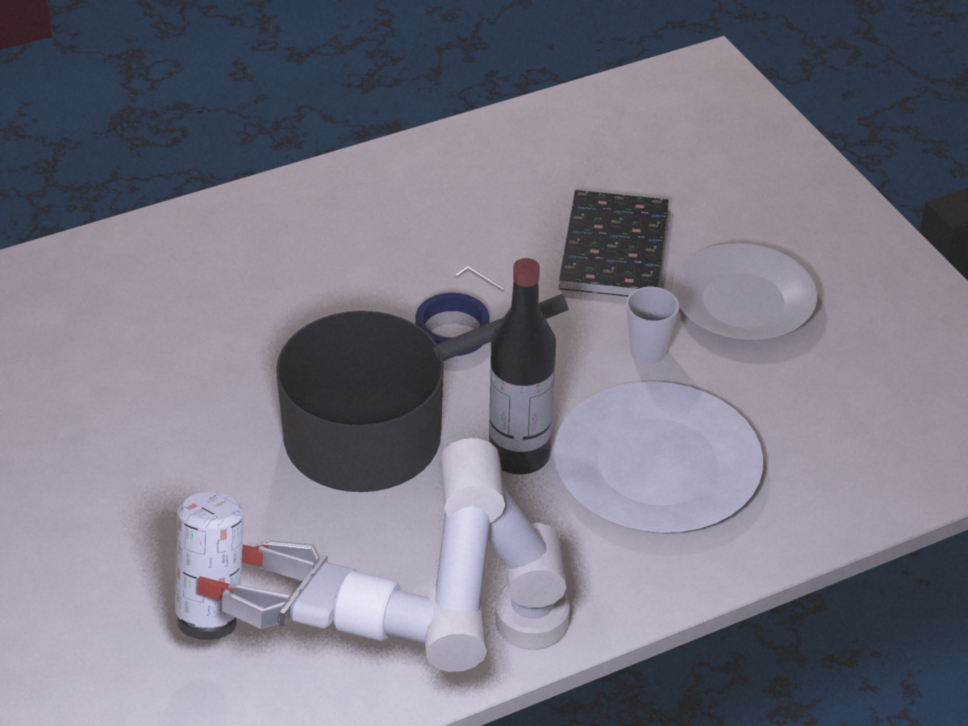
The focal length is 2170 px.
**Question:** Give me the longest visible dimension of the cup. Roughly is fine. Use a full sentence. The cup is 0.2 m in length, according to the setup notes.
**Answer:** The longest visible dimension of the cup is 0.2 m.

